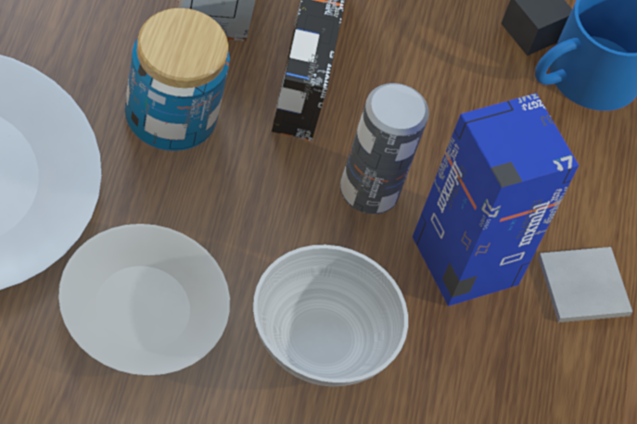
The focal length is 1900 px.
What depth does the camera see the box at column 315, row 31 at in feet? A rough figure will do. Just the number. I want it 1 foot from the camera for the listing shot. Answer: 6
